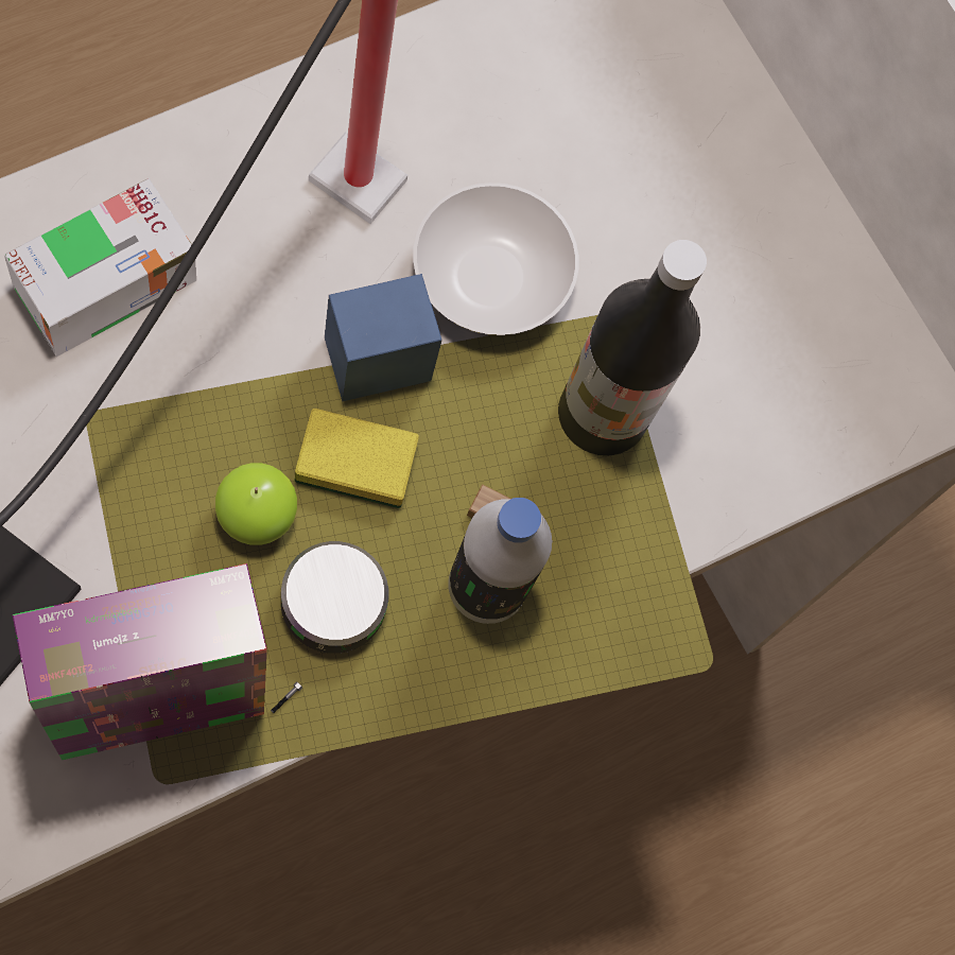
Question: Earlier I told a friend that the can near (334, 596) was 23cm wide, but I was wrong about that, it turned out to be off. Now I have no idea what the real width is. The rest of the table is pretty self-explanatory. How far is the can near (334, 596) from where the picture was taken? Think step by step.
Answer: Real size: about 8.4 cm
Endpoints: (280, 597), (387, 597)
Apparent size = 387 - 280 = 107 px
Focal length: about 1840 px
Depth = focal length * real size / apparent size = 1840 * 8.4 / 107 = 144.4 cm
